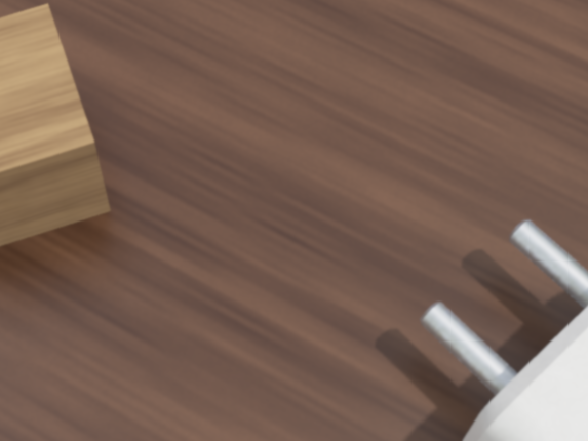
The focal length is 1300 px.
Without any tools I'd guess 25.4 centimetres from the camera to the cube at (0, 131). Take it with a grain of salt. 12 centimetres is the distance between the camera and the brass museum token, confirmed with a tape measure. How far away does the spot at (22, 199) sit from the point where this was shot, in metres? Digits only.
0.196
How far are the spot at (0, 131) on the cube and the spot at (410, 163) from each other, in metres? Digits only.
0.069
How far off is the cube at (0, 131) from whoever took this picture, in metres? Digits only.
0.188
